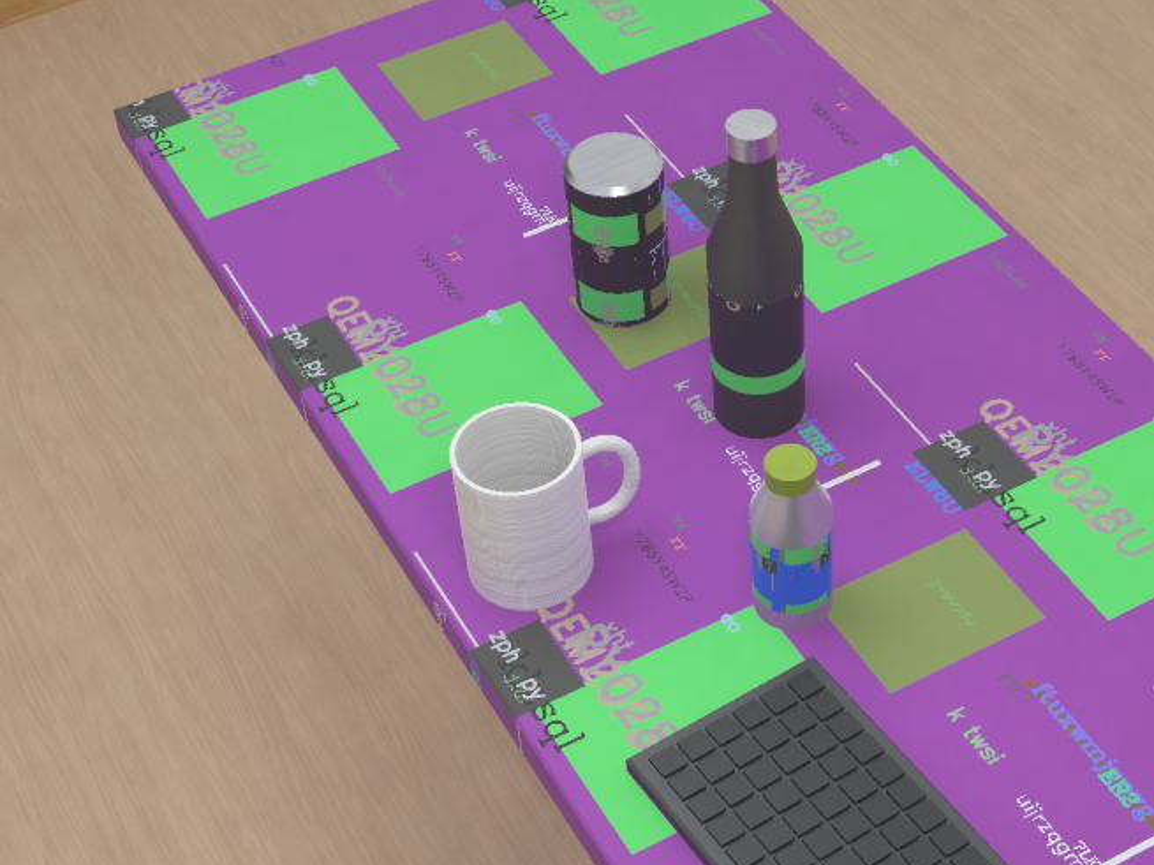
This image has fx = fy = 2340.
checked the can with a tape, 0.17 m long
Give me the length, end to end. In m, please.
0.17
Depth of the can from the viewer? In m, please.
1.97
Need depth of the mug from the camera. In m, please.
1.76
